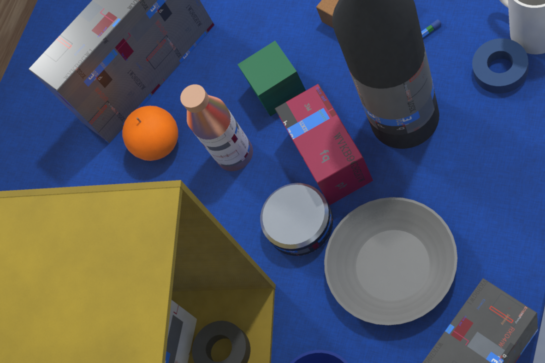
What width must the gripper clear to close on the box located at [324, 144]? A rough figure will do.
6 cm
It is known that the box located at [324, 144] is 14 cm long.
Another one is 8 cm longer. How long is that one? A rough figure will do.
22 cm
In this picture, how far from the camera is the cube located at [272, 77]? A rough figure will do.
119 cm
